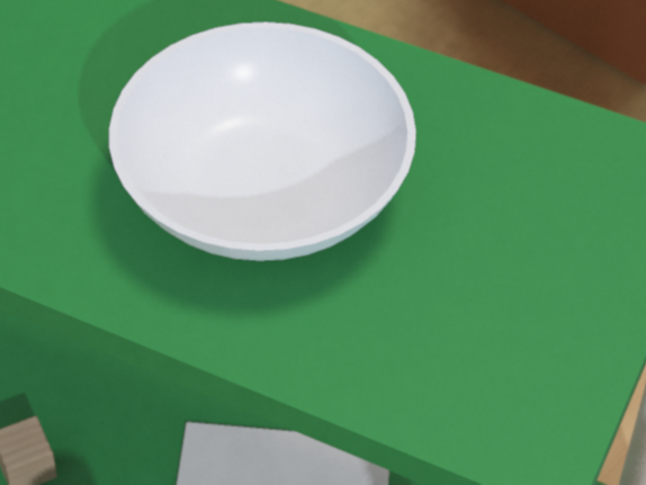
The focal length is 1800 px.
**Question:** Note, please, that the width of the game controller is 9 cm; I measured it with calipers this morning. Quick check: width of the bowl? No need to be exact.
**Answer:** 12 cm.

